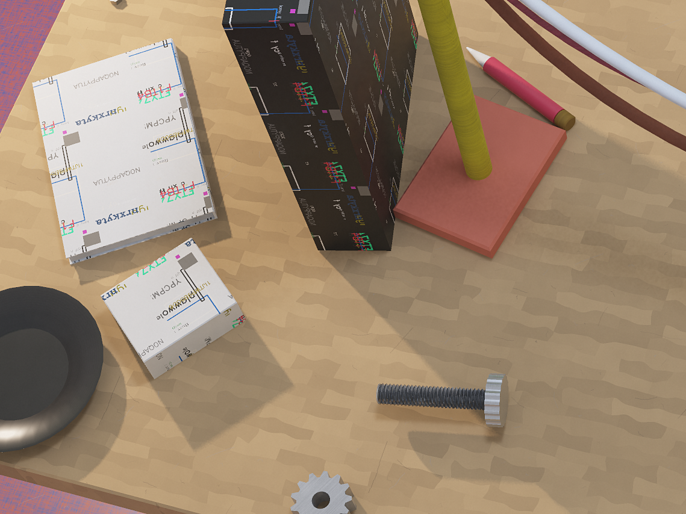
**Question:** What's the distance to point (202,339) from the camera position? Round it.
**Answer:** 1.5 m.

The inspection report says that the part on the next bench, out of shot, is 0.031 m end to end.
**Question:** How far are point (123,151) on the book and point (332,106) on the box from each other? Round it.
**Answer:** 0.3 m.

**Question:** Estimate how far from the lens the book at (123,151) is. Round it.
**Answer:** 1.6 m.

